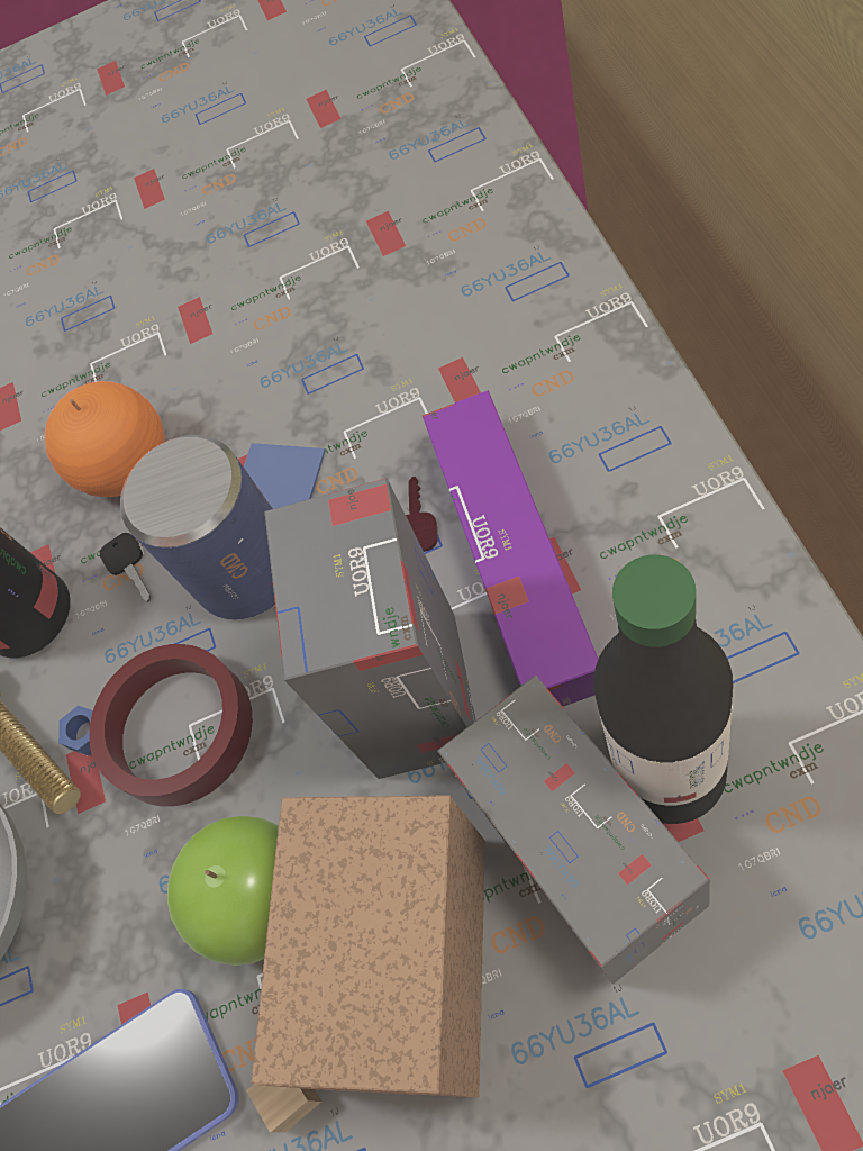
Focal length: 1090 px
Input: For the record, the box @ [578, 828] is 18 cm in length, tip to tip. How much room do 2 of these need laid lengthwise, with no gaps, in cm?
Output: 36 centimeters
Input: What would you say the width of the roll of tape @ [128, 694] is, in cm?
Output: 11.9 centimeters
